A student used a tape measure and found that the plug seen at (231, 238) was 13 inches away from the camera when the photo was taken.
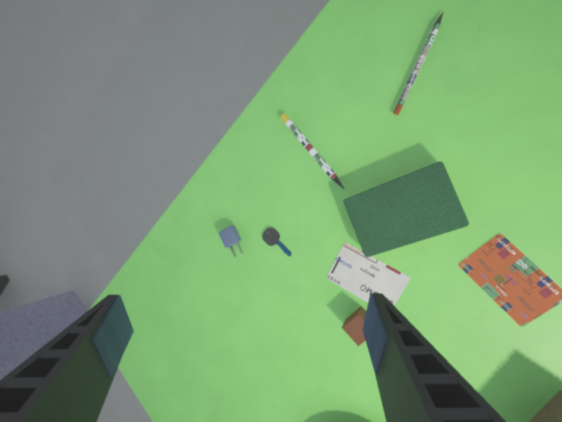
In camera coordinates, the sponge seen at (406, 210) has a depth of 10 inches.
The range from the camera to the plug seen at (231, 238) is 13 inches.
